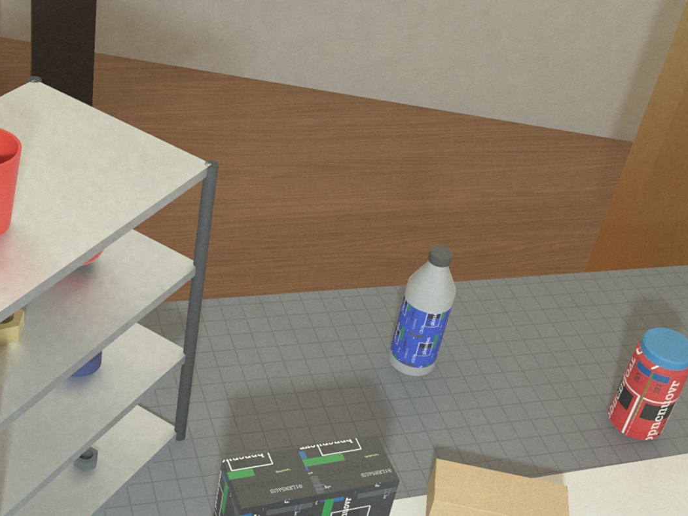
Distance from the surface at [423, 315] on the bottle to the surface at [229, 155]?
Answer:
199.5 centimeters.
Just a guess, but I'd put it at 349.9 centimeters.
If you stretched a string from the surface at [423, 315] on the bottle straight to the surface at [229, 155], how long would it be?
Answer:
199.5 centimeters.
